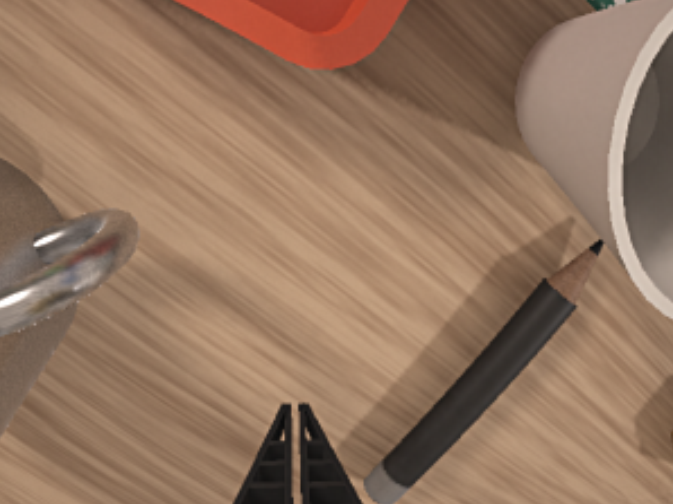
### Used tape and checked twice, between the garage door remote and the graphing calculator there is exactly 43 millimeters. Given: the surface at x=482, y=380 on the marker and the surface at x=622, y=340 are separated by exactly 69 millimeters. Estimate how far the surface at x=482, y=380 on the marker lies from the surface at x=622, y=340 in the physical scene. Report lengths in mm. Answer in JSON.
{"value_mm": 69}

